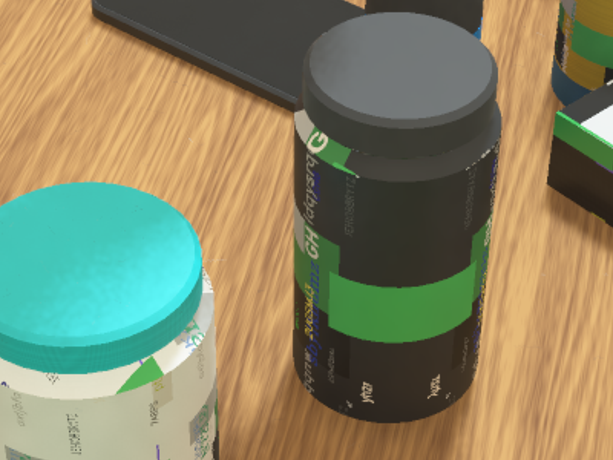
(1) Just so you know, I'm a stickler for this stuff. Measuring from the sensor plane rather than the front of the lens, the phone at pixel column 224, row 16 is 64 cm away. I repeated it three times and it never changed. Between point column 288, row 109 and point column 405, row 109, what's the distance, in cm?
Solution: 18.1 cm
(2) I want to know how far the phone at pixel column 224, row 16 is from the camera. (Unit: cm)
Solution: 64 cm
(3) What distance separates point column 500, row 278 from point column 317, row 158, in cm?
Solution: 12.3 cm
